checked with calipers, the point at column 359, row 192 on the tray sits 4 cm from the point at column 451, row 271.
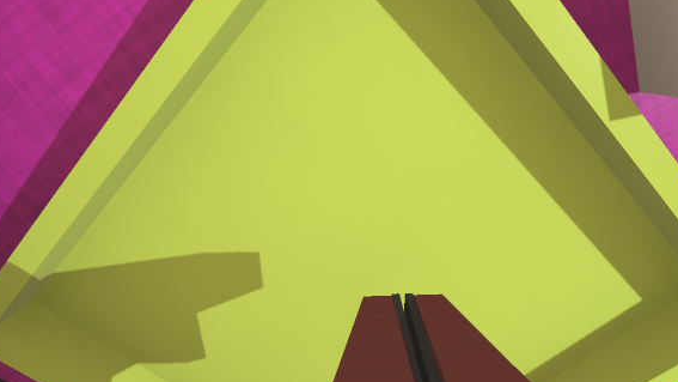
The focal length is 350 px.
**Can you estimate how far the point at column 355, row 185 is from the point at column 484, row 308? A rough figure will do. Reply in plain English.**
Straight line: 6 cm.

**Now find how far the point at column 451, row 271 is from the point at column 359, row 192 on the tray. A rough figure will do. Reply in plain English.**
4 cm

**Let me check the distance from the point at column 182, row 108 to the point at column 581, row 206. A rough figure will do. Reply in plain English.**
Straight line: 12 cm.

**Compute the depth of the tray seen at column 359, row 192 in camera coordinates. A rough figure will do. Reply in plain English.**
That's 10 cm.

